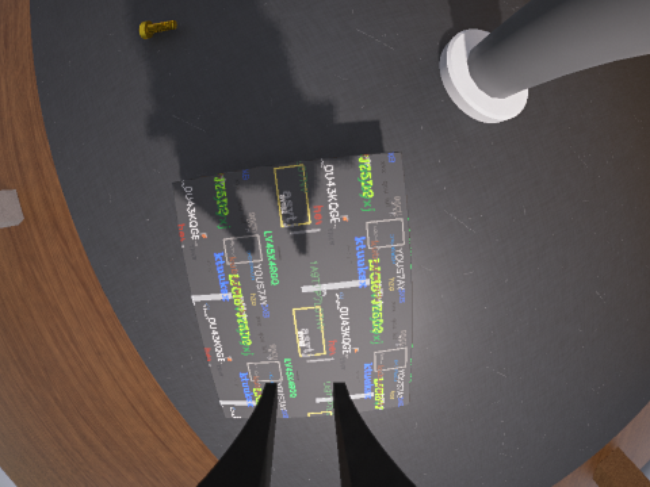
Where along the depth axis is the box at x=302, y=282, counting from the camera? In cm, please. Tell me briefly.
20.4 cm from the camera.

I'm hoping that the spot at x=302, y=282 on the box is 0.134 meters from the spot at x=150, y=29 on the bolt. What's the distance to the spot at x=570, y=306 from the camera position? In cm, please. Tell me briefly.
Depth: 27.2 cm.

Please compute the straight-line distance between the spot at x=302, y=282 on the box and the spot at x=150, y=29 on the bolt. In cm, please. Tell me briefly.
Around 27.2 cm, point to point.

